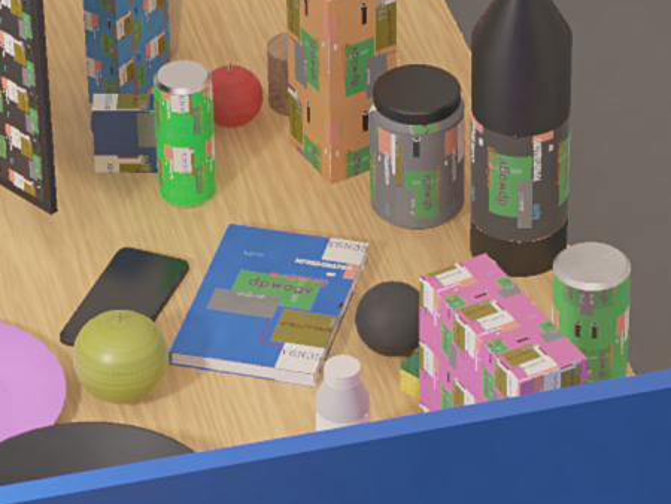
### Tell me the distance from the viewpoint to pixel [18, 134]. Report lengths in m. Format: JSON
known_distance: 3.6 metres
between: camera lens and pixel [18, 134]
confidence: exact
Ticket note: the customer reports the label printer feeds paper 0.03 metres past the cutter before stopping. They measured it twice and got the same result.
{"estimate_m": 3.6}

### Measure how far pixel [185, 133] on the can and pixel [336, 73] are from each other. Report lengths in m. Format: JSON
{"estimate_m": 0.15}

